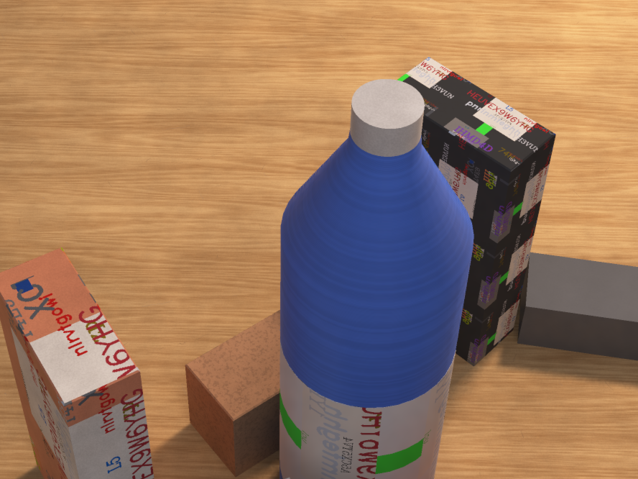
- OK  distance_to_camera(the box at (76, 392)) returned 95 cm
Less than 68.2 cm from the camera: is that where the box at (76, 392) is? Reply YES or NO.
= NO
